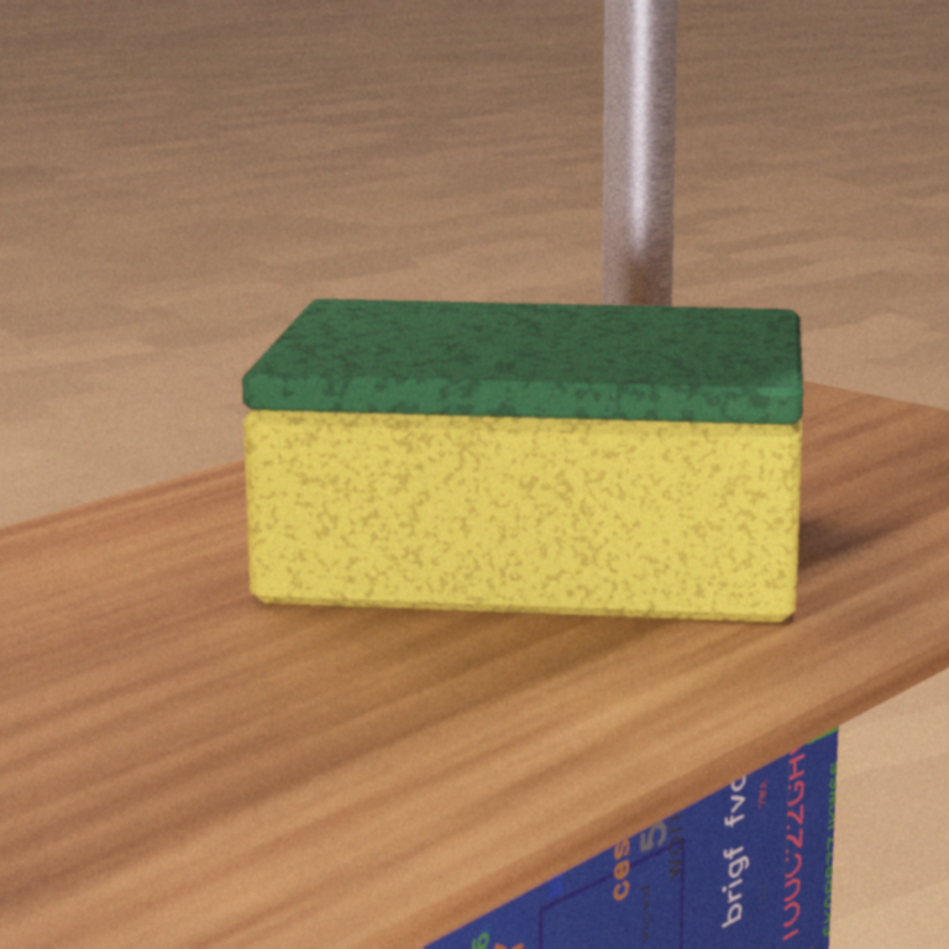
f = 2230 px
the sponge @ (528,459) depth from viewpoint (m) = 0.355
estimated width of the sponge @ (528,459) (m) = 0.089
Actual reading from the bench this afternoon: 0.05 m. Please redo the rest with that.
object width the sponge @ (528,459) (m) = 0.05
